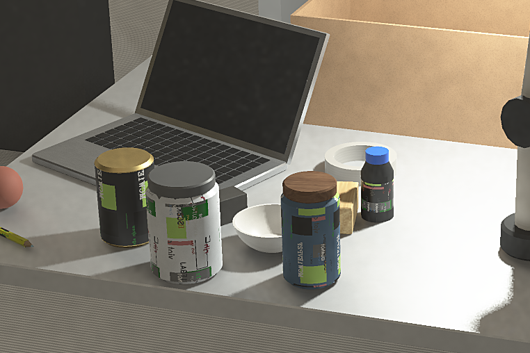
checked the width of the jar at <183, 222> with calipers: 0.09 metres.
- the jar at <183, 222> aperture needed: 0.09 metres.
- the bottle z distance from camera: 2.08 metres.
